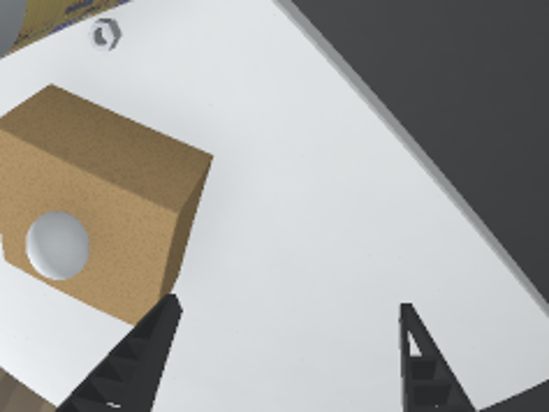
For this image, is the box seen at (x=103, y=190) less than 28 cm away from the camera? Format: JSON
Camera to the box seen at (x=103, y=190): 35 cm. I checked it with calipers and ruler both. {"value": false}
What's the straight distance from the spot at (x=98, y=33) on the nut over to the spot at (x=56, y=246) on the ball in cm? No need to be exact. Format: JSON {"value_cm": 19}
